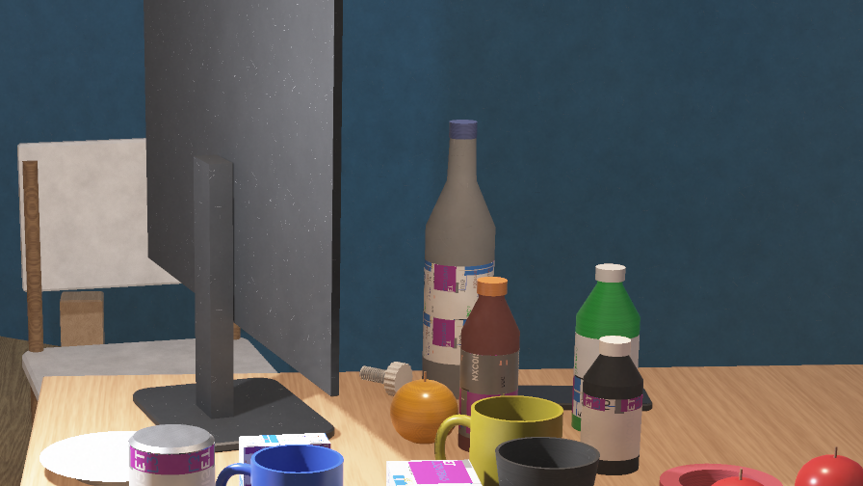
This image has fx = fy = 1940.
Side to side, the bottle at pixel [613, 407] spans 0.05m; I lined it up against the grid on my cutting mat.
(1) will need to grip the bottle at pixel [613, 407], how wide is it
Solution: 0.05m
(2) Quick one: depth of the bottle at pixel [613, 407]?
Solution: roughly 1.62m
